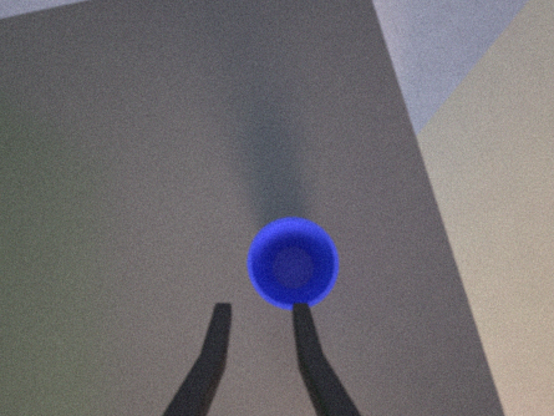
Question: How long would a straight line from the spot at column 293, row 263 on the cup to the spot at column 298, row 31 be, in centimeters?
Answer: 28.2 centimetres or so.

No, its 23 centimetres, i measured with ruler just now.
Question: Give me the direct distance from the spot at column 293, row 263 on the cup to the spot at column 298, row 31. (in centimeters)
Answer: I get 23 centimetres.

